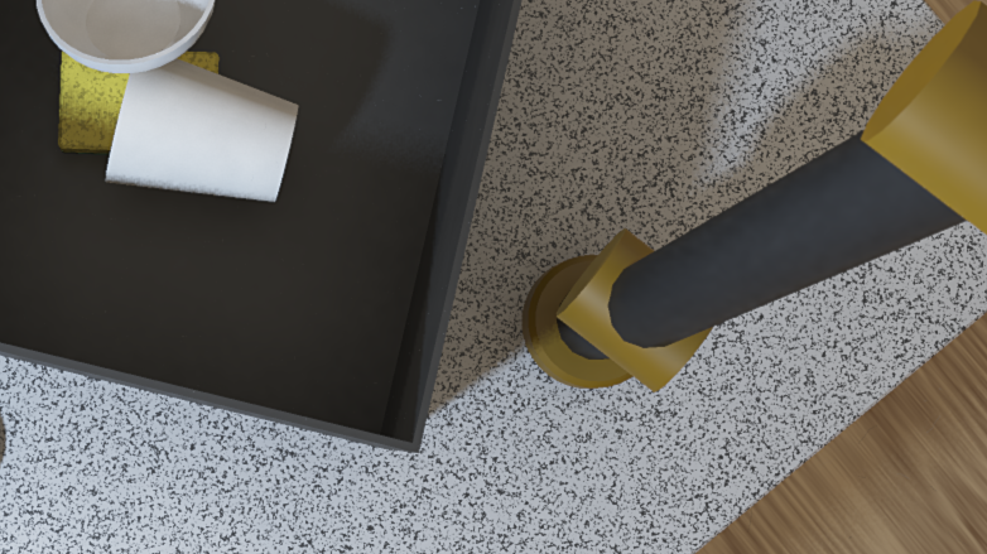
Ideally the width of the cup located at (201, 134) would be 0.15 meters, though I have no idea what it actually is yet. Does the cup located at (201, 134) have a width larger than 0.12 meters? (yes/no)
no
